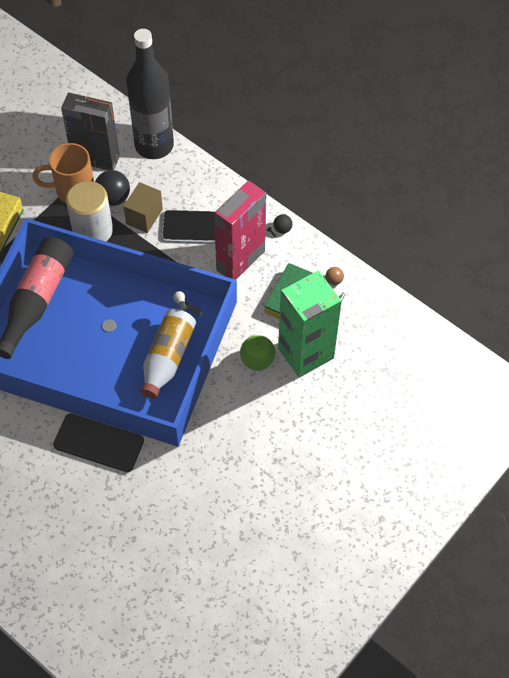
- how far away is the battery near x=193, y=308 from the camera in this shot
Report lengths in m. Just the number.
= 2.21
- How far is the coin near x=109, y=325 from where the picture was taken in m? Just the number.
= 2.2
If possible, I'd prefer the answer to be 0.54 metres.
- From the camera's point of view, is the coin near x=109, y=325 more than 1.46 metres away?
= Yes
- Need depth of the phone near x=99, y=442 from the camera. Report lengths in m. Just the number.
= 2.09
